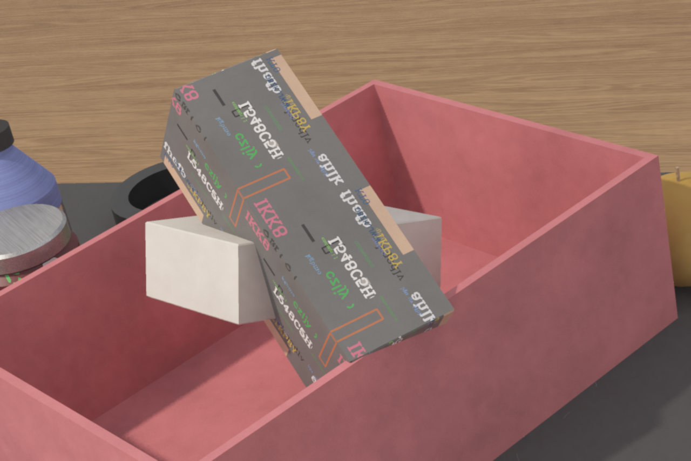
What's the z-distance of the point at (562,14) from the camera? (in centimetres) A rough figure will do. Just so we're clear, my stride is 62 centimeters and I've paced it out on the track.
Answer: 313 centimeters
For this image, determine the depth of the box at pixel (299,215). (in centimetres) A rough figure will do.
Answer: 92 centimeters
